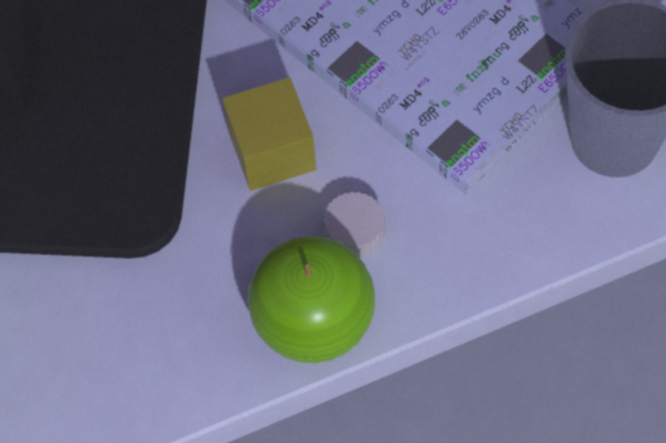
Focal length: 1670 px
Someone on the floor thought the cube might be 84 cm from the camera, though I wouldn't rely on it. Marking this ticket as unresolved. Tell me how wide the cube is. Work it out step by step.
Depth ≈ 88.3 cm
Edge pixels: (234, 145), (307, 122)
Size in pixels = √((307 - 234)² + (145 - 122)²) = 77 px
True size = depth × size in pixels / focal length = 88.3 × 77 / 1670 = 4.1 cm
